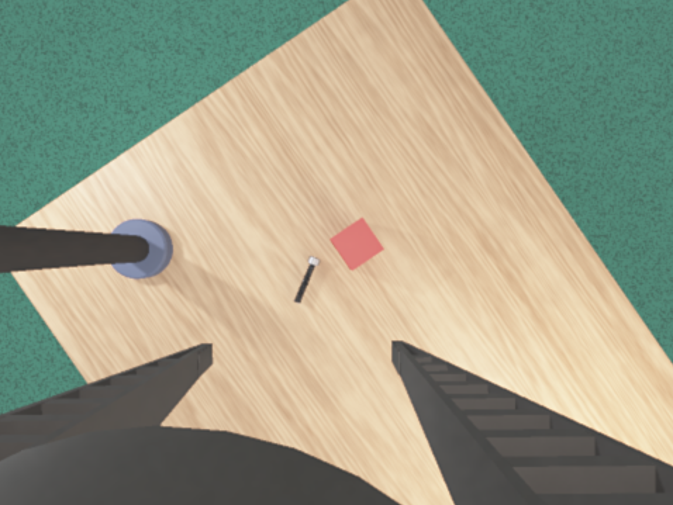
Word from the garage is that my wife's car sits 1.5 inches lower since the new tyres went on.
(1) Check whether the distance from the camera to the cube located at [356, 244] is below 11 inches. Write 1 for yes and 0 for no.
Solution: 0
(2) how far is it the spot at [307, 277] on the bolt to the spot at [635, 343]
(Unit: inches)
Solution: 20.6 inches
